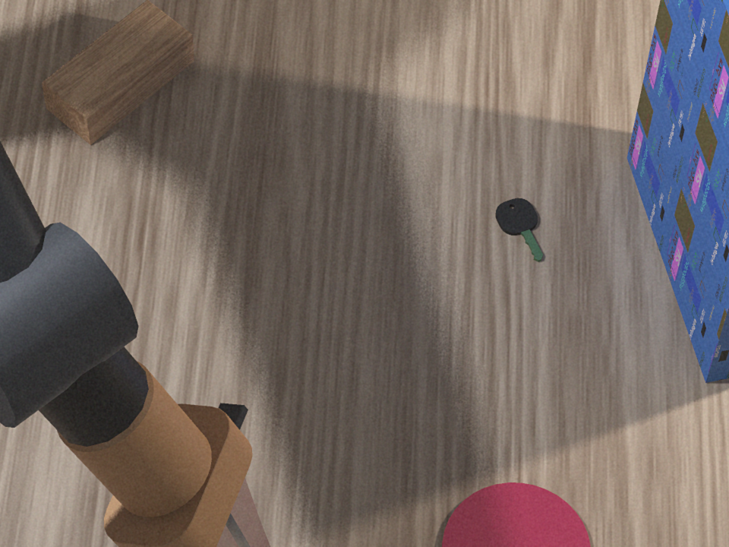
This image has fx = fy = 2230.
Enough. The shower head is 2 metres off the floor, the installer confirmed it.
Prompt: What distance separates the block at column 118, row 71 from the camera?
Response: approximately 1.61 metres

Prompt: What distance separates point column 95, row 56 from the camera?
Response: approximately 1.62 metres

